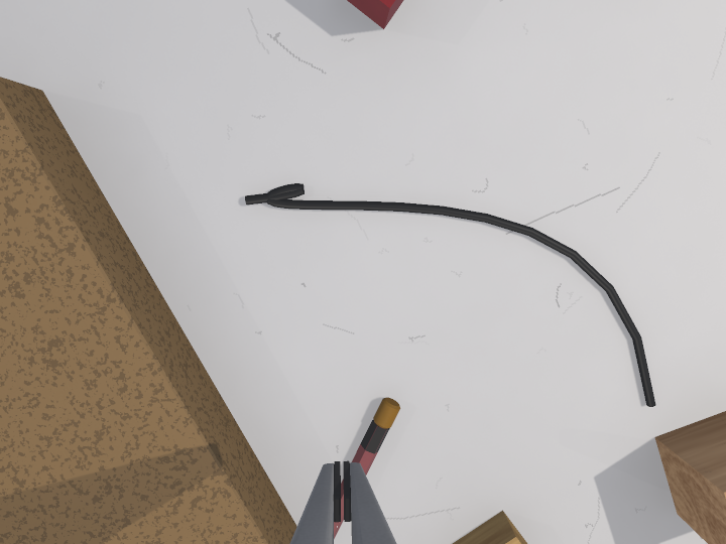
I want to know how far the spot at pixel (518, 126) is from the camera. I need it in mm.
212 mm

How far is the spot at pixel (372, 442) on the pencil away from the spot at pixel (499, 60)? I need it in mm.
172 mm

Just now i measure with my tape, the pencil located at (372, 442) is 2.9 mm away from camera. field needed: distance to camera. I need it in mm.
Roughly 224 mm. The 2.9 mm figure must have the wrong number or unit.

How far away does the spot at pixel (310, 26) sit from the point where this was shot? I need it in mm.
202 mm

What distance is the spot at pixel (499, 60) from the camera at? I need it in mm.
207 mm

